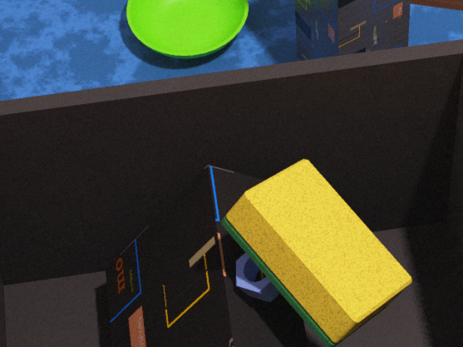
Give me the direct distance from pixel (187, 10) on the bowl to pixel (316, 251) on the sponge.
0.442 metres

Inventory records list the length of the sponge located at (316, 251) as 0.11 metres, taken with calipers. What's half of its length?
0.055 metres

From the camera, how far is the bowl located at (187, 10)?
1.304 metres

